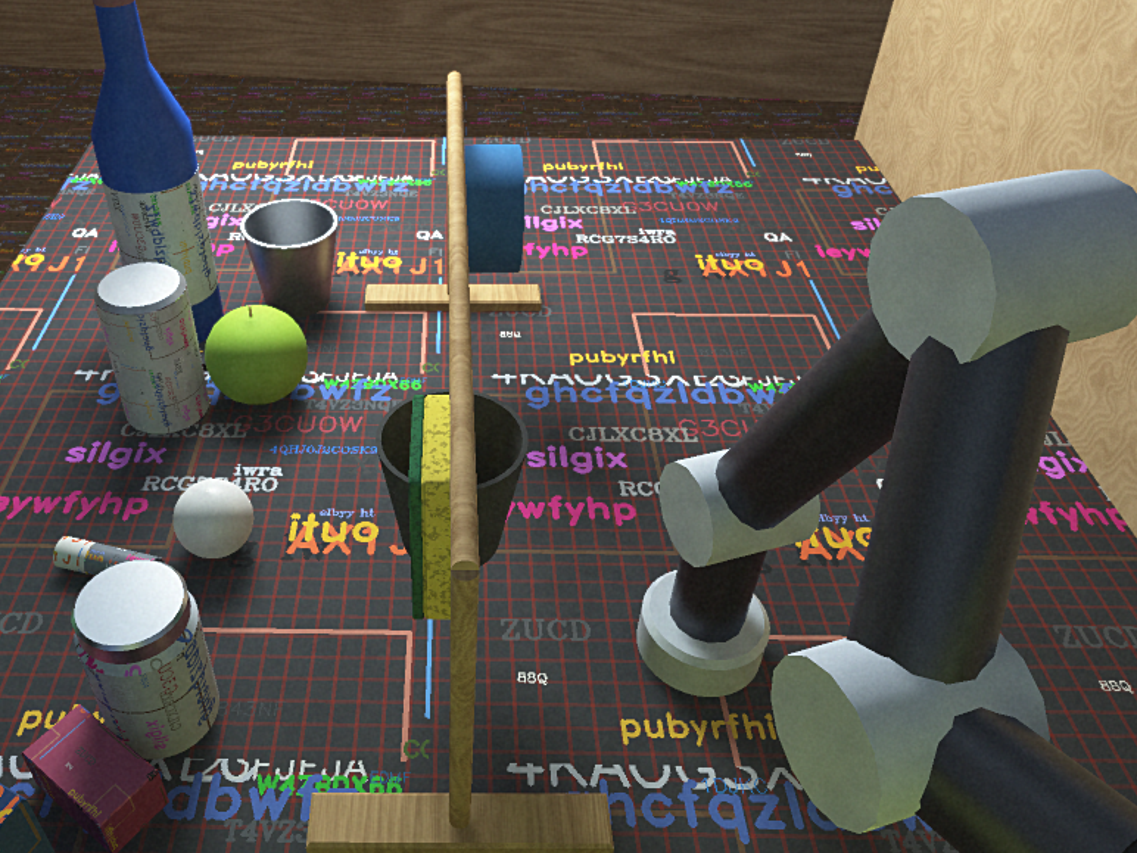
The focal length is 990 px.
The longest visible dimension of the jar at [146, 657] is 114 millimeters.
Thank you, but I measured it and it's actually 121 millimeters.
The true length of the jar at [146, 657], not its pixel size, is 121 millimeters.
